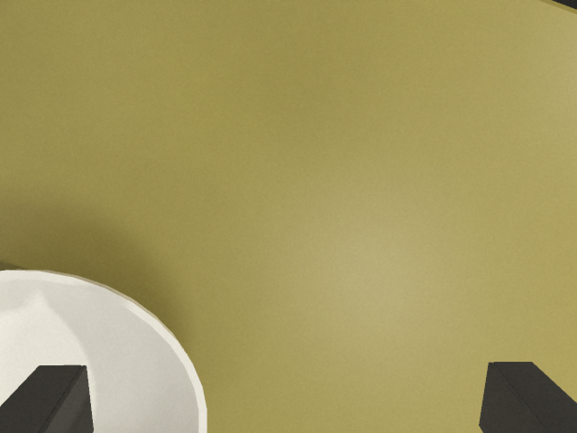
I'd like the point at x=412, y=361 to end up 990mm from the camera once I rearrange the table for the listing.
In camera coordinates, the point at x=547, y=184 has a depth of 197mm.
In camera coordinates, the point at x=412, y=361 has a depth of 220mm.
